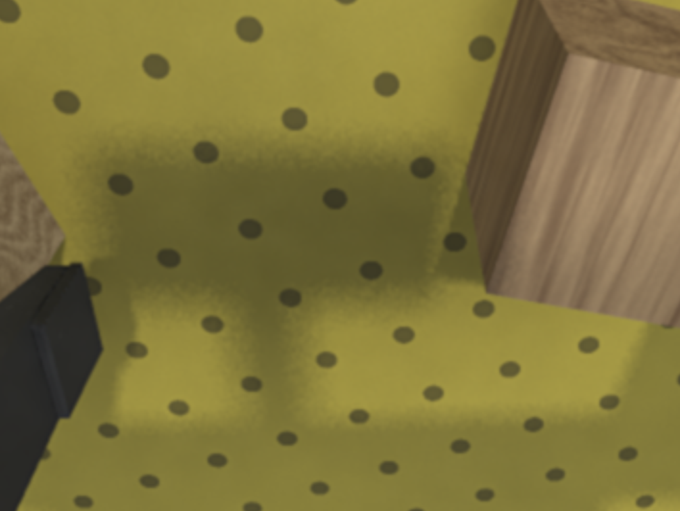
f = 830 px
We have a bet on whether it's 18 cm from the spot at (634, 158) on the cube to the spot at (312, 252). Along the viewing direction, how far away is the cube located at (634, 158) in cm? 11.2 cm
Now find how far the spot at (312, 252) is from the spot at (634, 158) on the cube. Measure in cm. 7.5 cm
